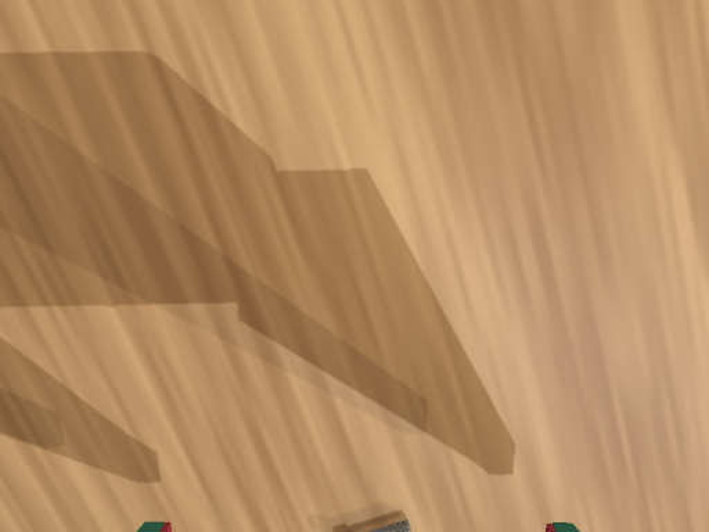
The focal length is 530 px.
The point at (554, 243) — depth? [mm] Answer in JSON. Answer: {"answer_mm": 108}
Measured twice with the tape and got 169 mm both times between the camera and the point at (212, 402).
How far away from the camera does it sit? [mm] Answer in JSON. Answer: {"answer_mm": 169}
